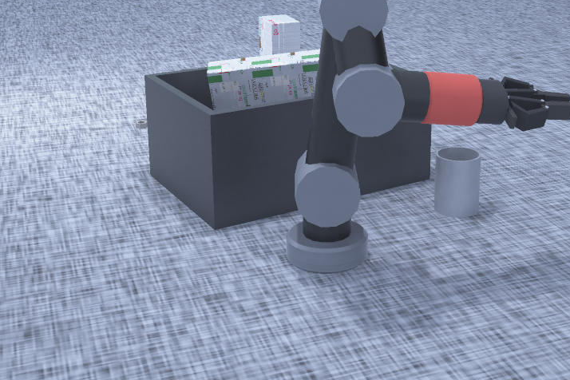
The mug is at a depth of 1.31 meters.
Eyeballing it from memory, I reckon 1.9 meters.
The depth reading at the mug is 1.31 meters.
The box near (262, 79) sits 1.38 meters from the camera.
